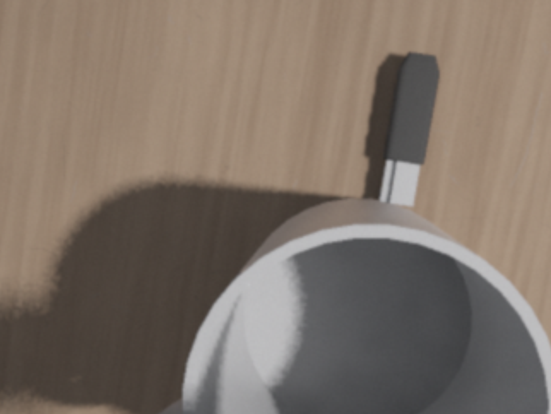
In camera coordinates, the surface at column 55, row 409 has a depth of 0.287 meters.
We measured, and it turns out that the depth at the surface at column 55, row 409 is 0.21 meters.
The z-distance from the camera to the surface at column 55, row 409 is 0.21 meters.
